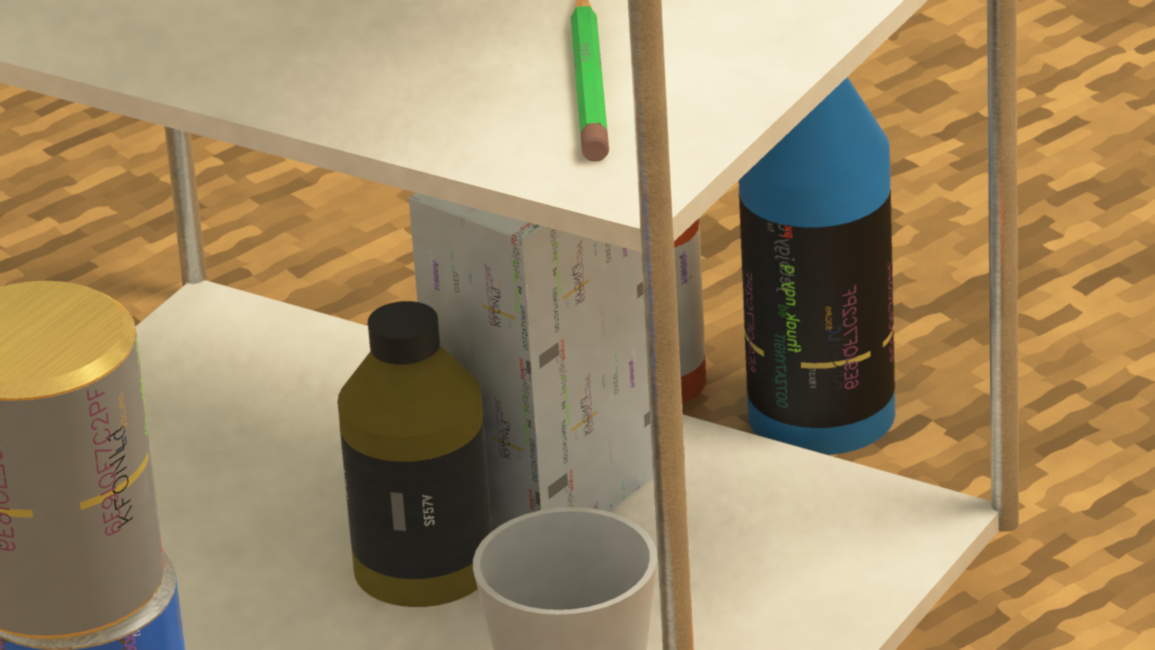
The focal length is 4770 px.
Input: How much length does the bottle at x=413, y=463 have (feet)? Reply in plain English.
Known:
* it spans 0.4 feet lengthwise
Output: The span of the bottle at x=413, y=463 along its longest direction is 0.4 feet.
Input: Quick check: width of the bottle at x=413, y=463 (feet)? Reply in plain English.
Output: Measured across, the bottle at x=413, y=463 comes to 0.2 feet.
